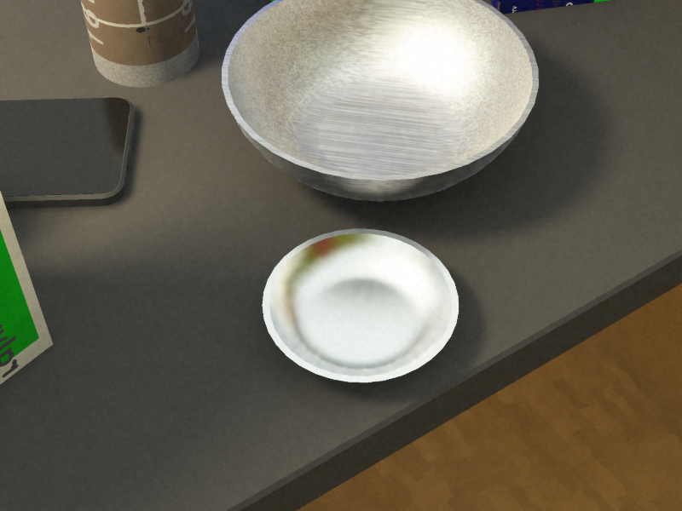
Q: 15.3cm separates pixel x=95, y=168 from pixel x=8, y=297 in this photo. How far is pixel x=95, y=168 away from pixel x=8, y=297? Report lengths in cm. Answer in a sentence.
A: I get 15.3cm.
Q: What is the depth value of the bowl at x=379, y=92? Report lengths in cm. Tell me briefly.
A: Depth: 76.7cm.
